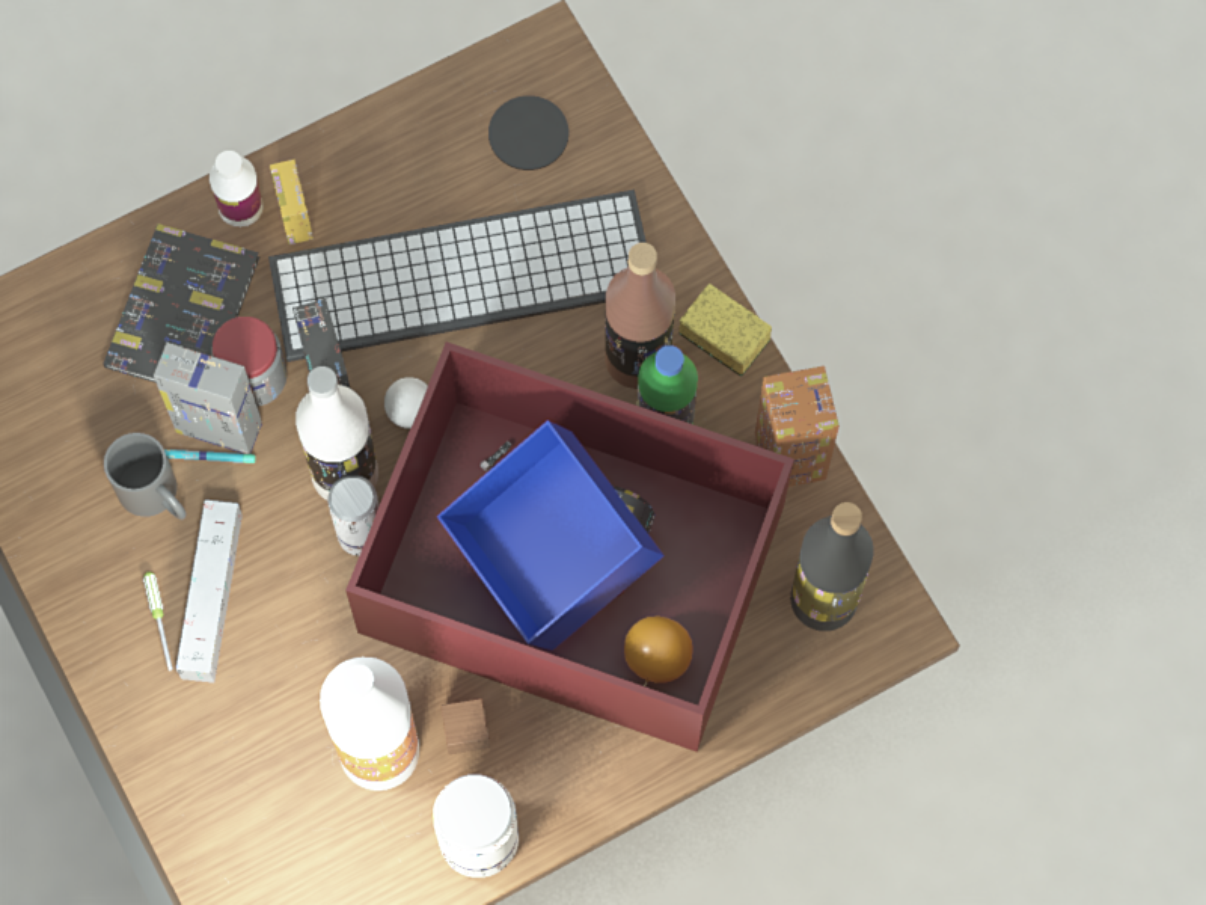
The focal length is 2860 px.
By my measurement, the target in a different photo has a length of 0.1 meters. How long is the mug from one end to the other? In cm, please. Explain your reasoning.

Distance from the camera ~ 319.2 cm
Endpoints: (123, 436), (157, 513)
Apparent span = sqrt((157 - 123)**2 + (513 - 436)**2) = 84 px
Real span = distance from the camera * apparent span / focal length = 319.2 * 84 / 2860 = 9.4 cm
